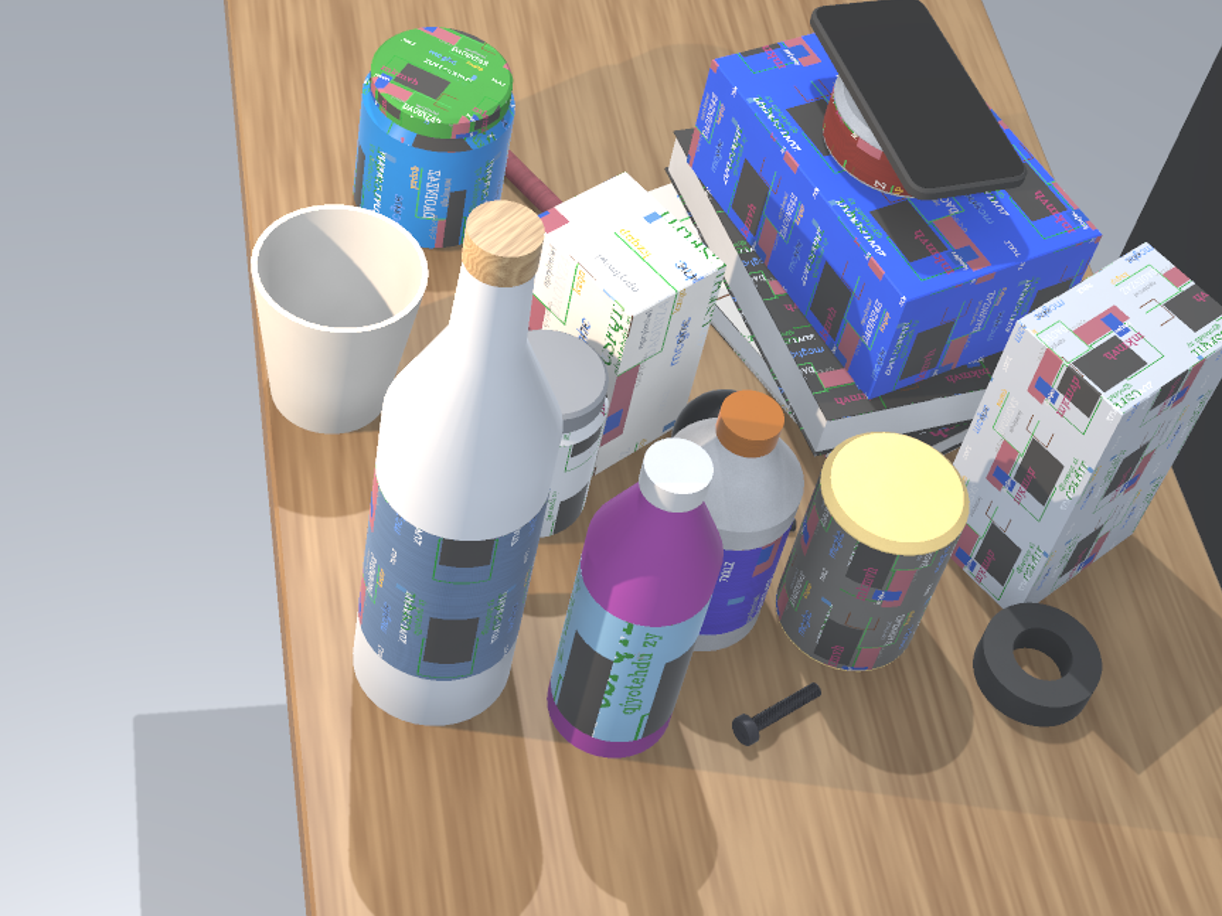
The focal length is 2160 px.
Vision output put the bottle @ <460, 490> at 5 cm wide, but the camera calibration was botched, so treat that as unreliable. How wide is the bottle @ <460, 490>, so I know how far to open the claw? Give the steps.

Distance ≈ 90.0 cm
Endpoints: (377, 450), (553, 475)
Apparent size = √((553 - 377)² + (475 - 450)²) = 178 px
Actual size = distance × apparent size / focal length = 90.0 × 178 / 2160 = 7.4 cm
